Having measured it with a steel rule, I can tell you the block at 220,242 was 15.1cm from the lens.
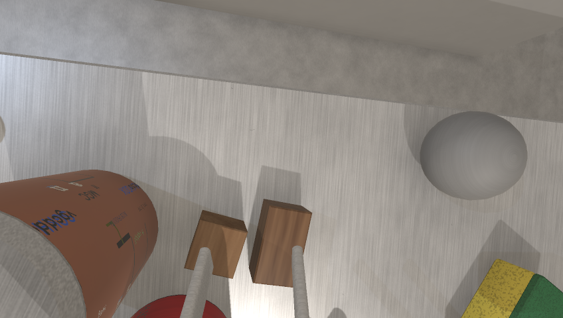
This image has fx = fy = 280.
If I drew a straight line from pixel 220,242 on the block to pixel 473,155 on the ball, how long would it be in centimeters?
14.8
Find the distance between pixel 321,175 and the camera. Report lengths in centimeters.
19.1
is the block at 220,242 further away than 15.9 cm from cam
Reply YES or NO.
NO
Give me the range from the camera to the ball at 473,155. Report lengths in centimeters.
15.7
